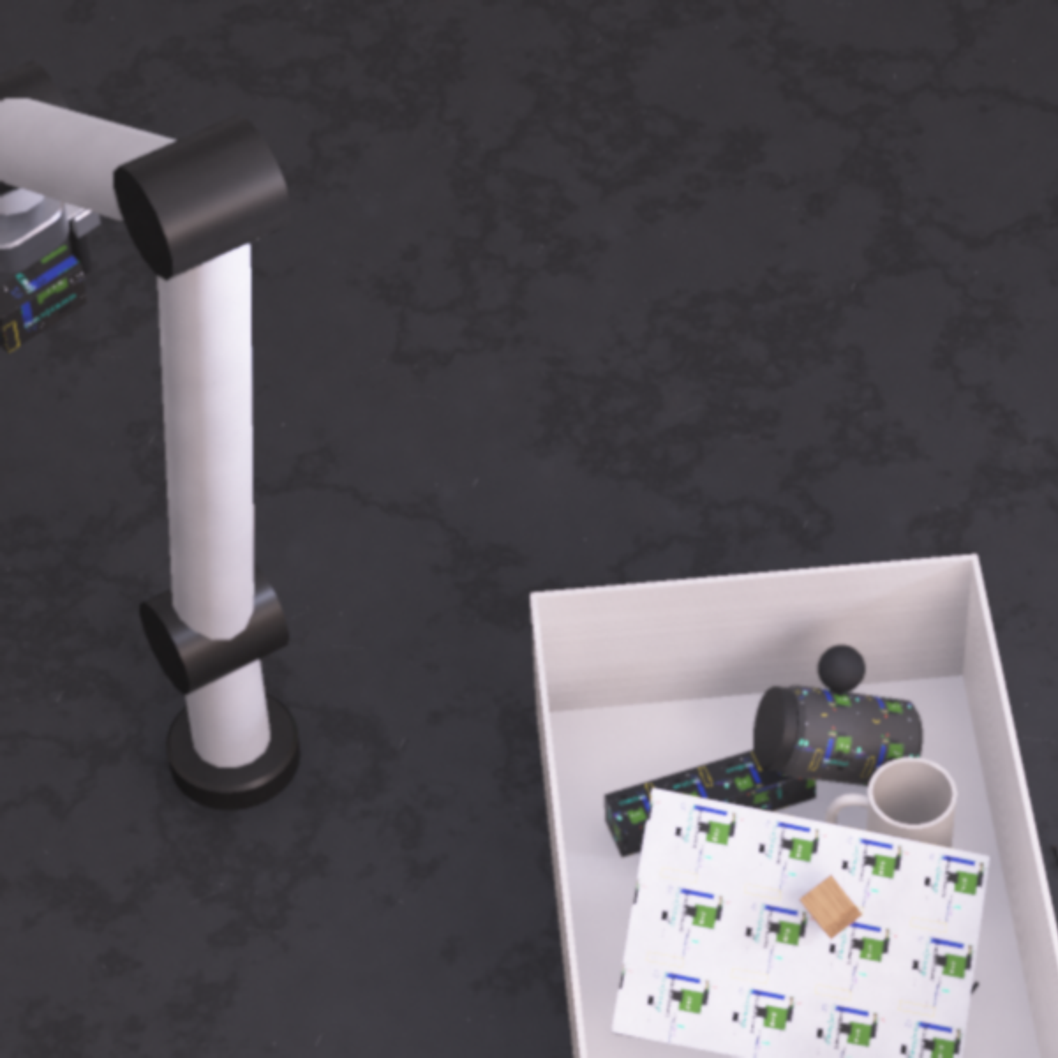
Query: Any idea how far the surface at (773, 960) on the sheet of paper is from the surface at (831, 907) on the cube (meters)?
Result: 0.07 m
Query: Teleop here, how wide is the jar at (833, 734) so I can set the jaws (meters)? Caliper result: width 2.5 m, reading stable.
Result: About 0.08 m, going by the photo. Is 2.5 m a typo?
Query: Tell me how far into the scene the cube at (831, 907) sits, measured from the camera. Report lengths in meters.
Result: 3.08 m
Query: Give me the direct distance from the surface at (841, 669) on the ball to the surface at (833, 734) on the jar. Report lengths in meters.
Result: 0.06 m
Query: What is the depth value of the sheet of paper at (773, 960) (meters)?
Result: 3.1 m
